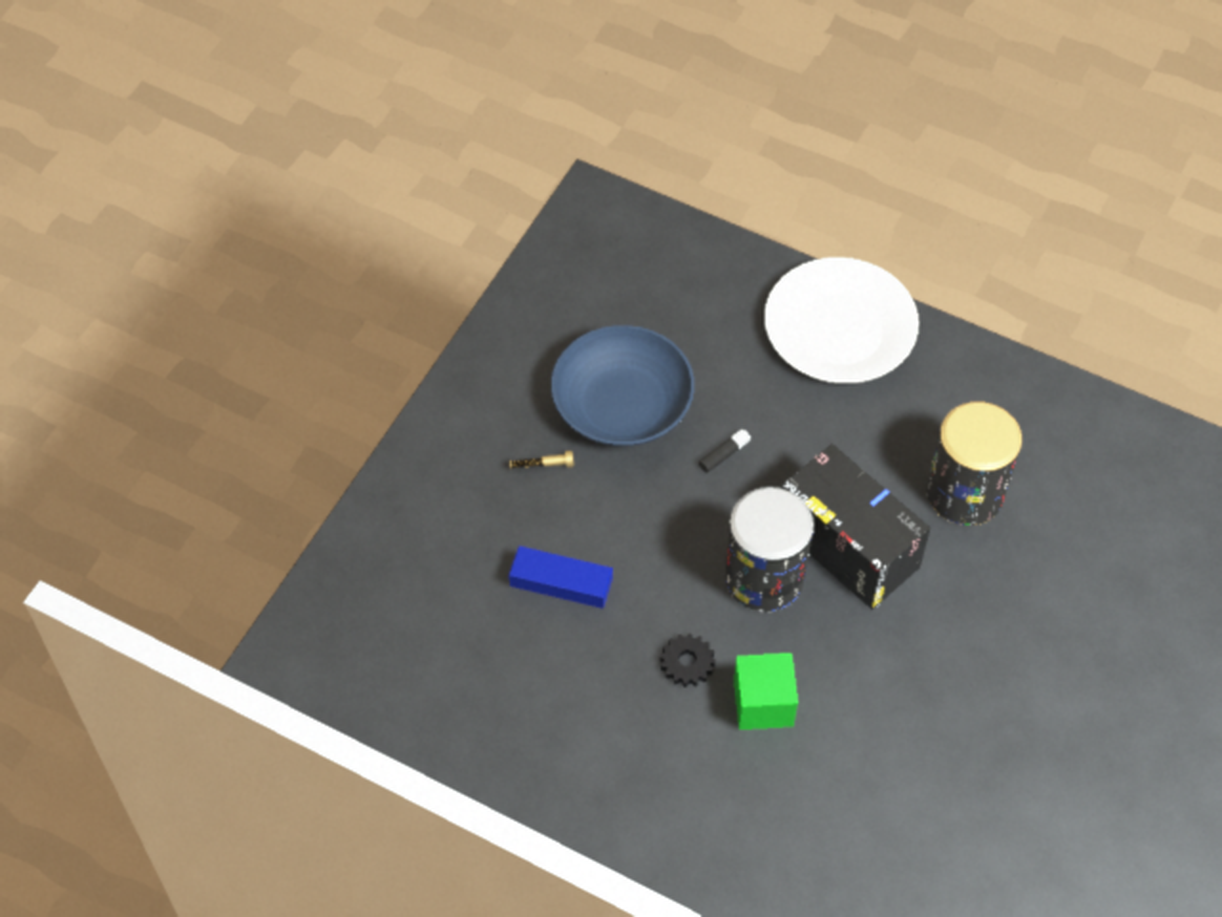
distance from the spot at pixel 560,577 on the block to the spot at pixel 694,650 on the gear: 0.14 metres.
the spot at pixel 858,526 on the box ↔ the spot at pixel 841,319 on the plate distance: 0.29 metres.
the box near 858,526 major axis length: 0.14 metres.
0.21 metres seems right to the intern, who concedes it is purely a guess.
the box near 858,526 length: 0.14 metres.
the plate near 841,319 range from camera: 2.16 metres.
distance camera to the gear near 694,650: 1.96 metres.
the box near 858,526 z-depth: 1.95 metres.
